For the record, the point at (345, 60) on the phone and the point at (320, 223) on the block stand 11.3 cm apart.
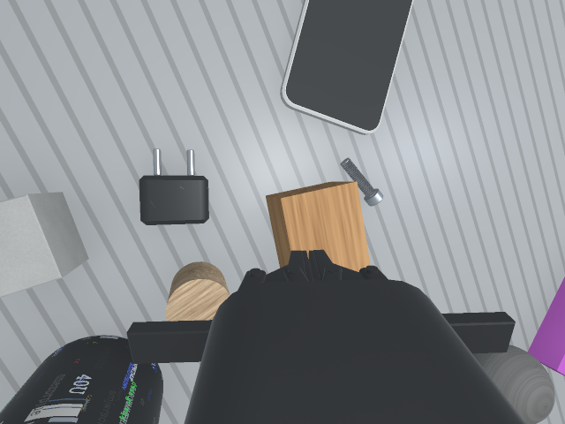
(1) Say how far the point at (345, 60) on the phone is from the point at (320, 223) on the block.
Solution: 11.3 cm
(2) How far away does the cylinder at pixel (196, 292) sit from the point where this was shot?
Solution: About 17 cm
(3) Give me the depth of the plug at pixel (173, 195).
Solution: About 18.5 cm
